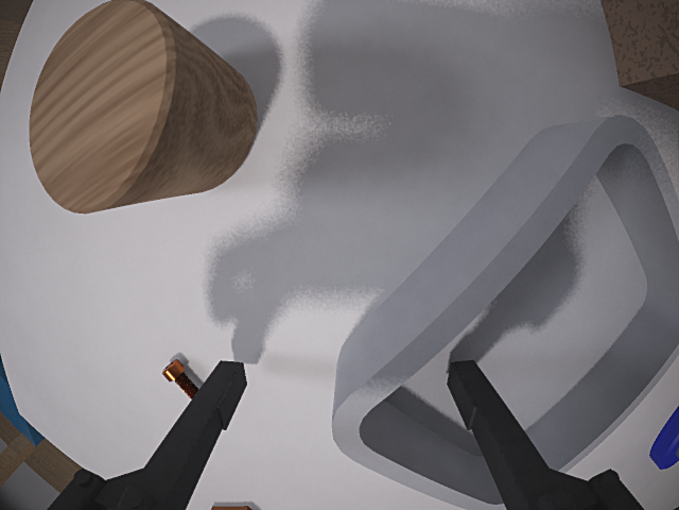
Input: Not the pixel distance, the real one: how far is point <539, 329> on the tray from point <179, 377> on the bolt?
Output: around 13.9 cm
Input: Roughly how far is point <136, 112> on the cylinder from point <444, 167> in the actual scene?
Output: around 8.1 cm
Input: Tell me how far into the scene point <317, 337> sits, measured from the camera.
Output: around 10.3 cm
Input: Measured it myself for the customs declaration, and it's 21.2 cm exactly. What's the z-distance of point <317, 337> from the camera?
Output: 21.2 cm
